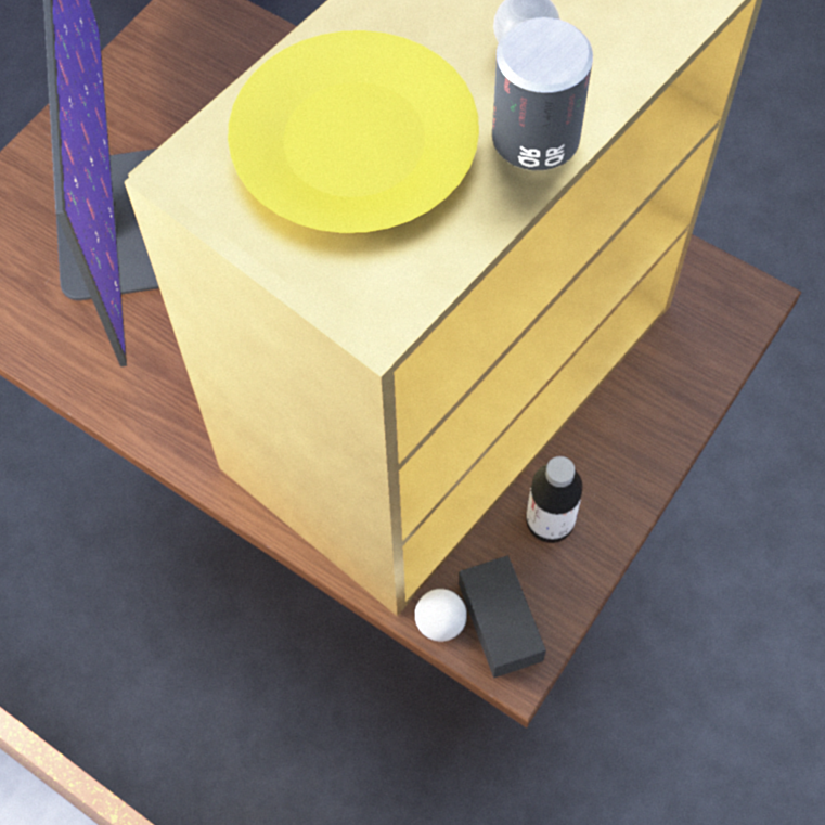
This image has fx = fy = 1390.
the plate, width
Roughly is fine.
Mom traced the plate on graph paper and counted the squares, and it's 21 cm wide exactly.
You said it's 21 cm.

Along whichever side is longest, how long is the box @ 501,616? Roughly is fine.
12 cm end to end.

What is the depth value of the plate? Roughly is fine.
The depth is 118 cm.

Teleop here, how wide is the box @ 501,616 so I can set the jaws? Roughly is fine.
6 cm wide.

